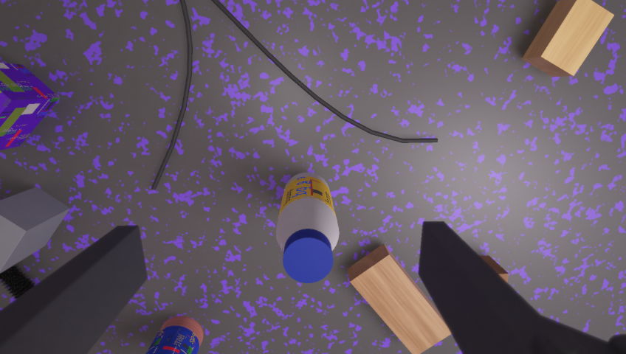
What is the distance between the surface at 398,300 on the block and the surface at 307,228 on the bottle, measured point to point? About 16.9 centimeters
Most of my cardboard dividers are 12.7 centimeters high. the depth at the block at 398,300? About 32.8 centimeters
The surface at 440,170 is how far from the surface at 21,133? About 37.3 centimeters
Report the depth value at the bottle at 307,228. About 21.2 centimeters
